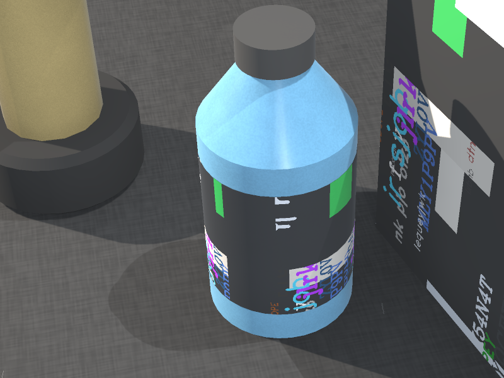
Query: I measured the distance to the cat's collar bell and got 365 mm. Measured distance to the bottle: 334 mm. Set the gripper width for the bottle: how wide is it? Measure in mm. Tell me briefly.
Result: 52 mm wide.
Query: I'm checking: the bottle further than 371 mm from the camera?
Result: nope
